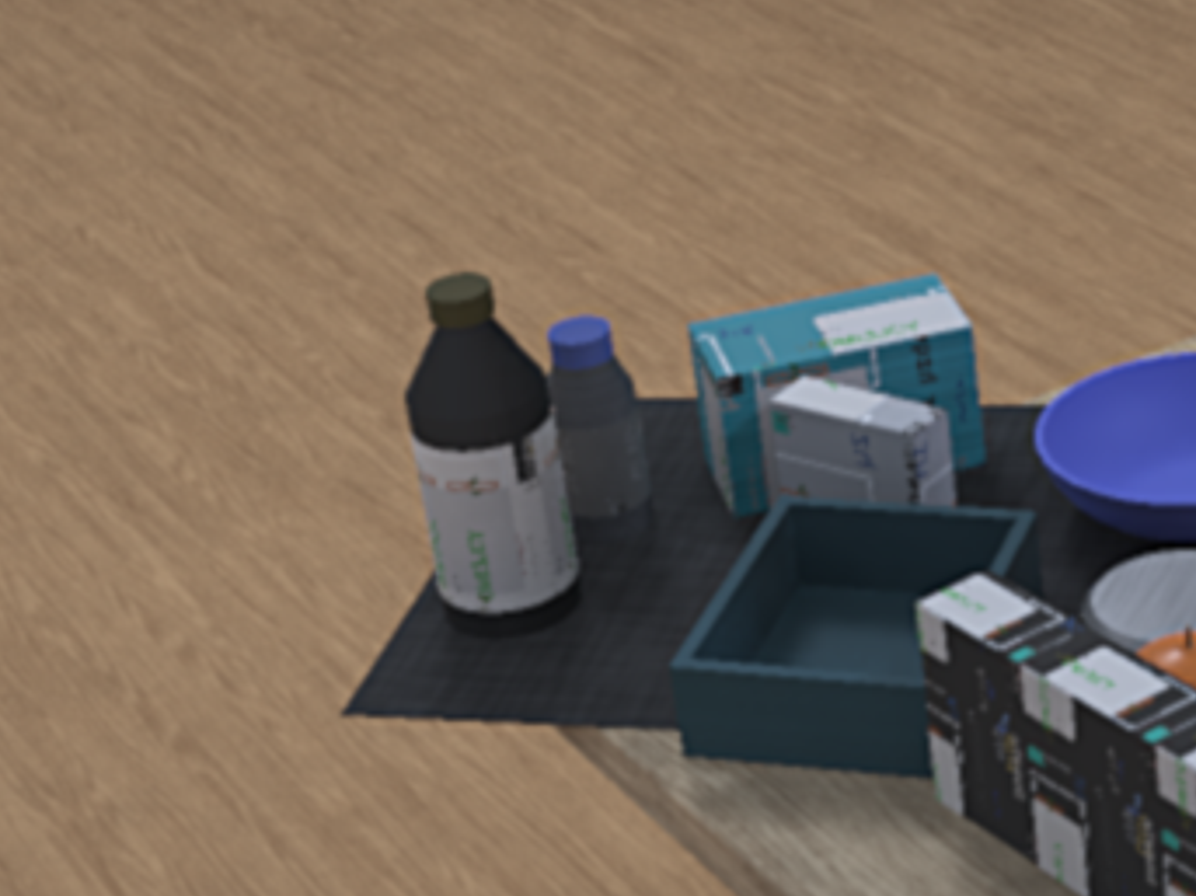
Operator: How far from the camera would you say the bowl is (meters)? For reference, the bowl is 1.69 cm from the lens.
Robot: It looks closer to 1.69 m, so I'd double-check that 1.69 cm.
